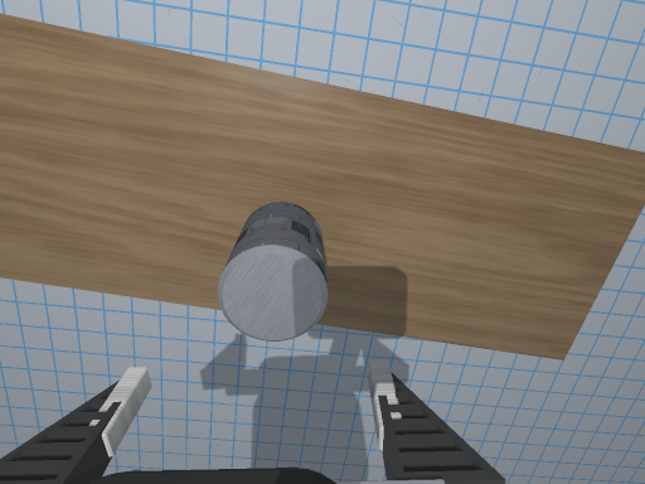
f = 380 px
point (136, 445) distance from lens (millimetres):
448
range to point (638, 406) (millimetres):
455
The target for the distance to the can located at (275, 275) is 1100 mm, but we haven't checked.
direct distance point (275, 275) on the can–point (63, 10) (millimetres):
255
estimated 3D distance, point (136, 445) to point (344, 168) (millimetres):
400
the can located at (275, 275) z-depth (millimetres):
248
